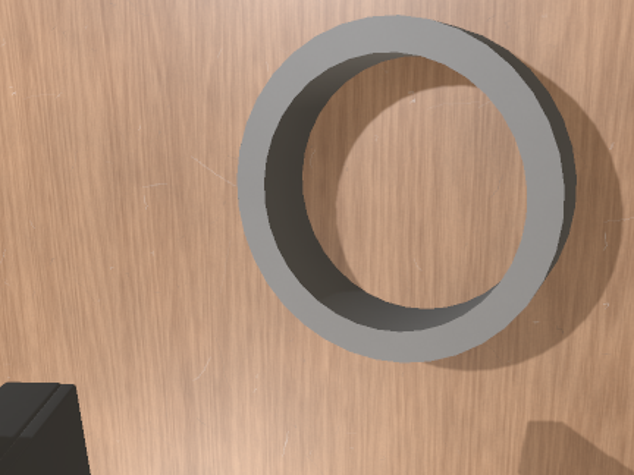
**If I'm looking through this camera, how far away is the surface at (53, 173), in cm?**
28.3 centimeters

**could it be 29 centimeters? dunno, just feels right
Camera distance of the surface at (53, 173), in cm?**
28.3 centimeters

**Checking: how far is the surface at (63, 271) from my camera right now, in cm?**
29 centimeters

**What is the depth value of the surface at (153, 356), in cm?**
27.8 centimeters

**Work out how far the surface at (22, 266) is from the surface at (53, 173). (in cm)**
4.3 centimeters

